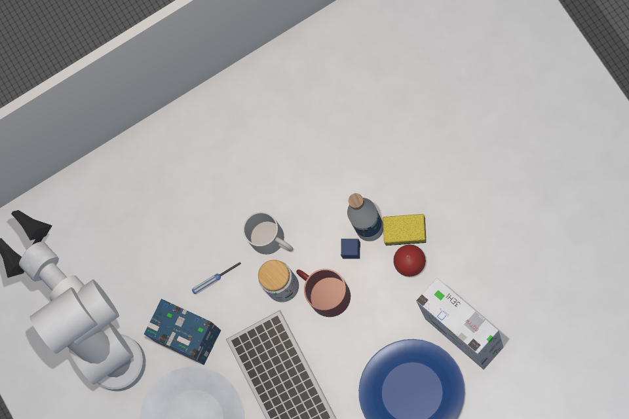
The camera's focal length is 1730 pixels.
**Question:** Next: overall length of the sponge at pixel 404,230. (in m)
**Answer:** 0.09

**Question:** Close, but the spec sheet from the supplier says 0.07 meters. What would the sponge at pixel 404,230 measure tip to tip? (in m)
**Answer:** 0.07

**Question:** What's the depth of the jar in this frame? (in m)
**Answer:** 2.82

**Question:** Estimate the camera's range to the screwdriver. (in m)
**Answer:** 2.92

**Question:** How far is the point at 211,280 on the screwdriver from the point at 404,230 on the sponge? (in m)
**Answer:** 0.34

